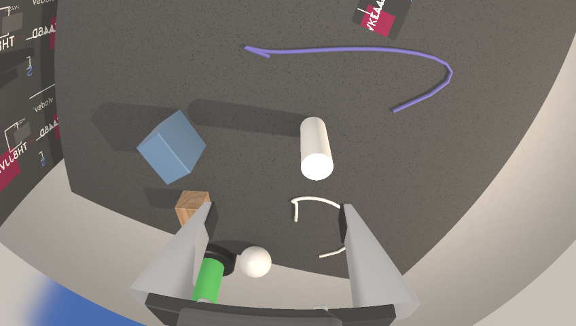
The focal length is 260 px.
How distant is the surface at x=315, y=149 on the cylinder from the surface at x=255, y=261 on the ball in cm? 25.2 centimeters
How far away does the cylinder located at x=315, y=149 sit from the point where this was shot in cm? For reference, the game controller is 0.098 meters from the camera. 24.4 centimeters
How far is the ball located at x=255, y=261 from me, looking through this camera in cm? 40.5 centimeters
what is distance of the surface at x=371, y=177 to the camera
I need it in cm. 35.6 centimeters
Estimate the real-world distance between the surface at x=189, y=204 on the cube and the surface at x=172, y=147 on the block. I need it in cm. 11.8 centimeters
